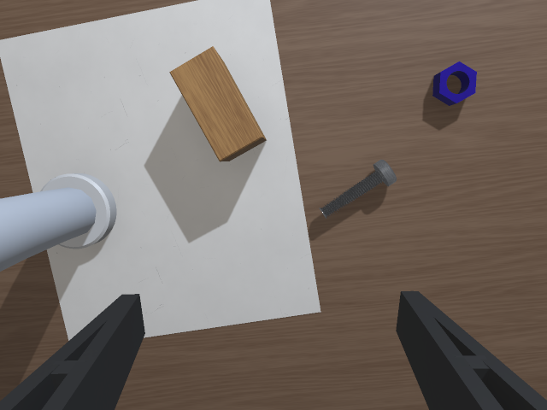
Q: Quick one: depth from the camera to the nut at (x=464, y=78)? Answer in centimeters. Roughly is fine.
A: The nut at (x=464, y=78) sits about 43 cm away.
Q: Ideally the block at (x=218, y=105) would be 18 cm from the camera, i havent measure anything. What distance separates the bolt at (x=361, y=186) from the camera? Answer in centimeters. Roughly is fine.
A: 44 cm from the camera.
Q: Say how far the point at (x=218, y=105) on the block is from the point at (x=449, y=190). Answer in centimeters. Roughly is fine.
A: I get 28 cm.
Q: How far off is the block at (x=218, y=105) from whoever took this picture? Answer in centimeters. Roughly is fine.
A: The block at (x=218, y=105) sits about 38 cm away.
